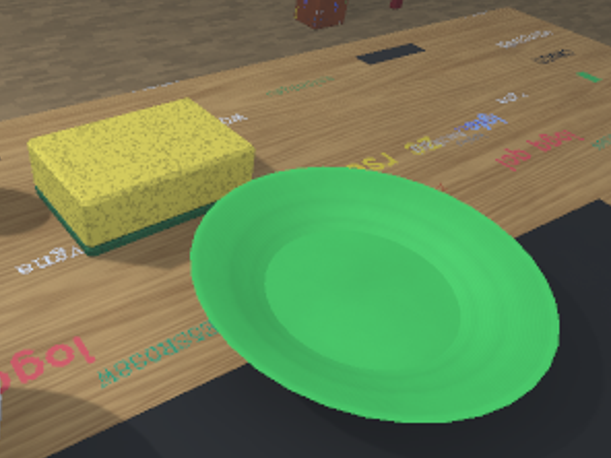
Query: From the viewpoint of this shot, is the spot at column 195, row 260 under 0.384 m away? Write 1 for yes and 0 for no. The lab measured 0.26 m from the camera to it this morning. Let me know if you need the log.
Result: 1
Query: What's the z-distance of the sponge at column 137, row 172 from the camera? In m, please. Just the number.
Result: 0.284
